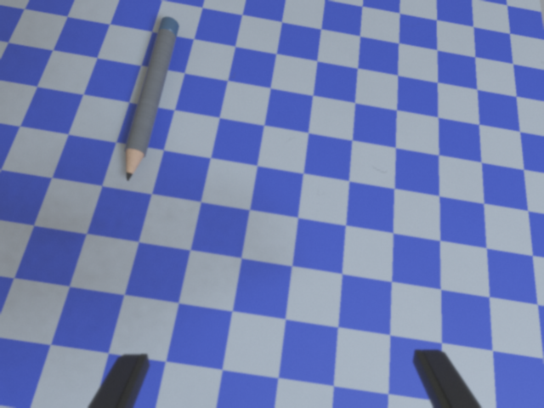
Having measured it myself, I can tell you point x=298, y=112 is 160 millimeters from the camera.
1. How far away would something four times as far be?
640 millimeters
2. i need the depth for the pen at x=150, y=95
~147 millimeters
